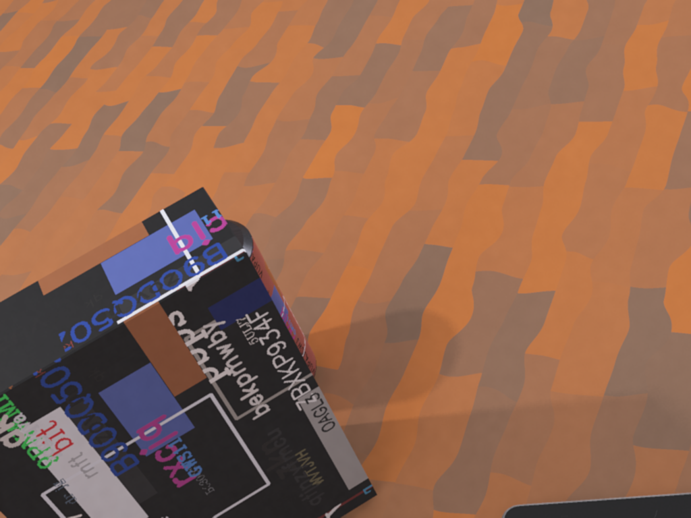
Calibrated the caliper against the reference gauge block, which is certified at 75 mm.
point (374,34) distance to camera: 1002 mm
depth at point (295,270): 817 mm
